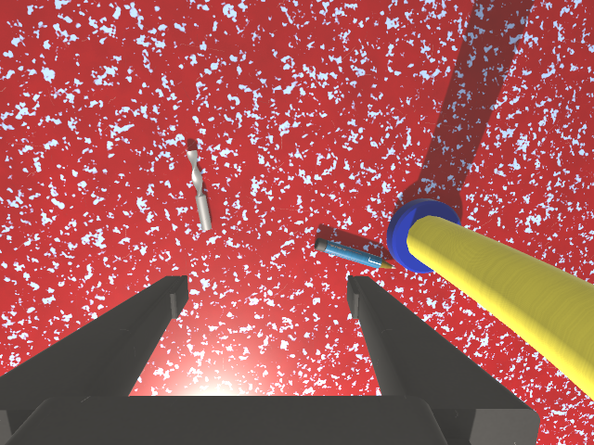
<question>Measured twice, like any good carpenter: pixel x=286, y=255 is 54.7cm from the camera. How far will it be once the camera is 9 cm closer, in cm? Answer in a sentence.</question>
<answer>Going by the figure you gave, it's 45.7 cm.</answer>
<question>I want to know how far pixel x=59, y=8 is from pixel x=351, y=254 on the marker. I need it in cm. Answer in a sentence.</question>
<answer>The distance from pixel x=351, y=254 on the marker to pixel x=59, y=8 is 45.8 cm.</answer>
